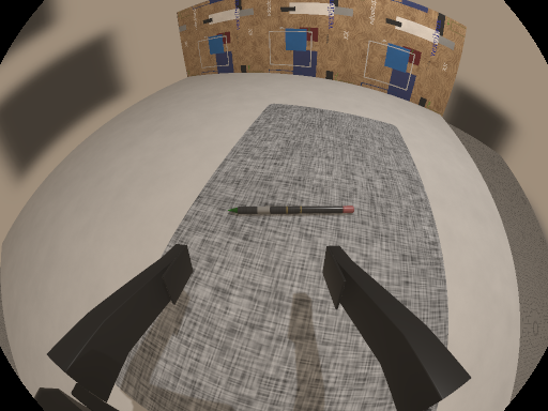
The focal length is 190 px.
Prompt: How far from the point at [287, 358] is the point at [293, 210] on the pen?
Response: About 0.132 metres apart.

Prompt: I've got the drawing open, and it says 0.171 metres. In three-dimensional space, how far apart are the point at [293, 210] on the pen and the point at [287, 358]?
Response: 0.171 metres

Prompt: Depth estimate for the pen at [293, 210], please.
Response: 0.242 metres from the camera.

